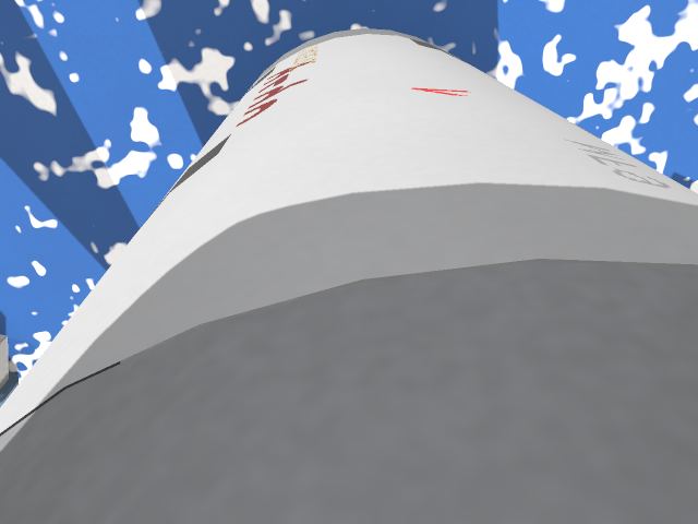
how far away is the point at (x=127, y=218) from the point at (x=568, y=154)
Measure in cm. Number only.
11.6
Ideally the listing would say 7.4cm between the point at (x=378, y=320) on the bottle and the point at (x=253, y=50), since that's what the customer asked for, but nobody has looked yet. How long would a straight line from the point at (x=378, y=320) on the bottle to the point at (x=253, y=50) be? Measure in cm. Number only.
10.6
